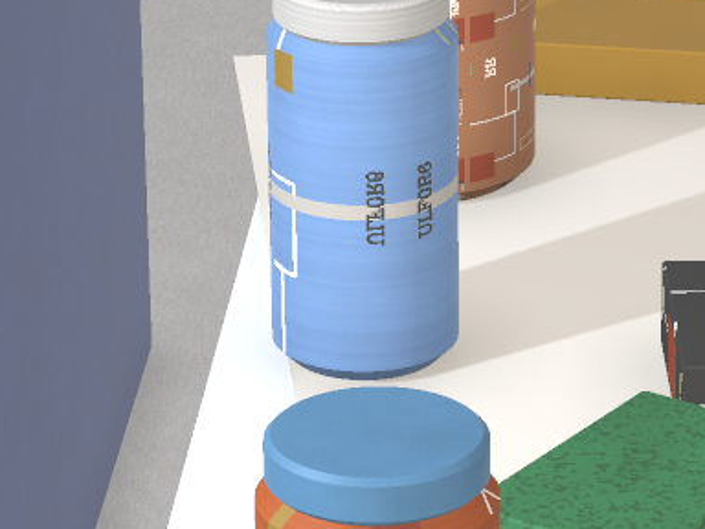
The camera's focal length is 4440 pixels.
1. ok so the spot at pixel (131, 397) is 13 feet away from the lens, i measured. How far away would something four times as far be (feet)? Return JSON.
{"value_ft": 52}
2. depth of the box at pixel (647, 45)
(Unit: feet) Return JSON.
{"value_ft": 7.1}
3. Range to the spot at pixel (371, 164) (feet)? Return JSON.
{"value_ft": 6}
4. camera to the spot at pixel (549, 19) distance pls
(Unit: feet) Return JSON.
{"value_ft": 7.2}
